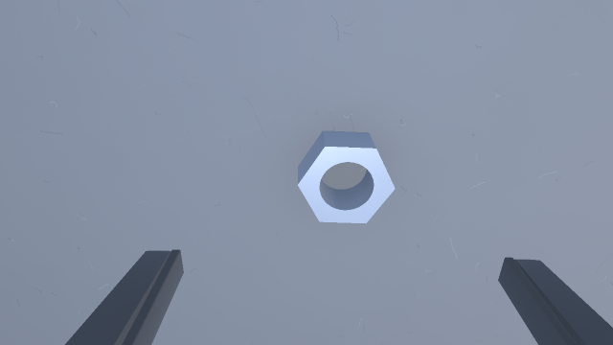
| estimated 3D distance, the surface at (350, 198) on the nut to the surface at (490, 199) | 2.5 inches |
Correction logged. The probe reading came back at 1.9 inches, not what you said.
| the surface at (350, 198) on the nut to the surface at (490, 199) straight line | 1.9 inches |
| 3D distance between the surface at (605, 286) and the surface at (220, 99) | 6.1 inches |
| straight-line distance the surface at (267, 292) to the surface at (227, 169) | 2 inches |
